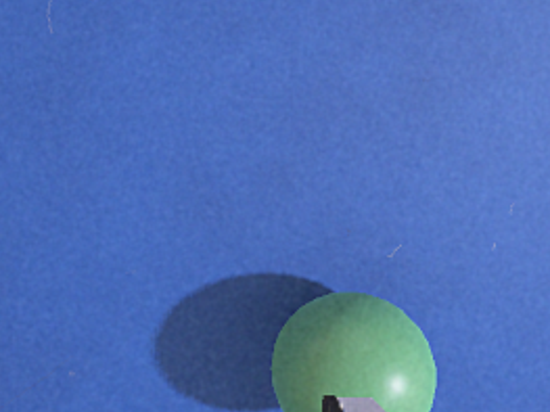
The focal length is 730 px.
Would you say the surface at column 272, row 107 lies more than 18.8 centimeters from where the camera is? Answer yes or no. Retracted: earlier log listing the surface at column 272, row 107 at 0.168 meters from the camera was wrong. yes
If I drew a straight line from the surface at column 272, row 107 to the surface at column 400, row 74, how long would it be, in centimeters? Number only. 4.7
